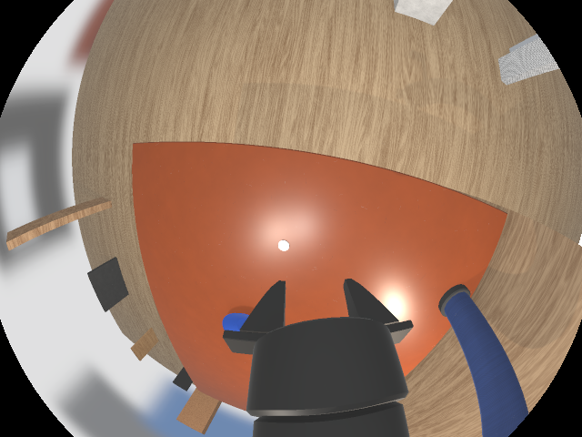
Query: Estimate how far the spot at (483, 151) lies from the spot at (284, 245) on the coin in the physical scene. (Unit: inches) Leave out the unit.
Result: 56.6
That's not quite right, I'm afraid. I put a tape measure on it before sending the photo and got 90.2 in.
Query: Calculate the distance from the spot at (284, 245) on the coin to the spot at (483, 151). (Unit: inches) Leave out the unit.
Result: 90.2
